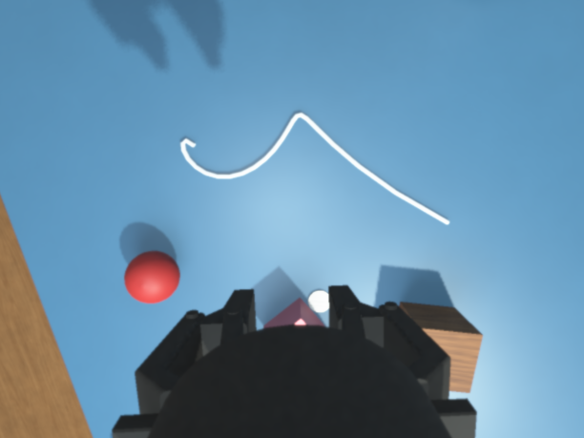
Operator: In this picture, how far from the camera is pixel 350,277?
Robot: Maybe 37 cm.
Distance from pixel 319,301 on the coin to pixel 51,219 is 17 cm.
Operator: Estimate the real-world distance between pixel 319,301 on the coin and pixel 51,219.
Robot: That's given as 17 cm.
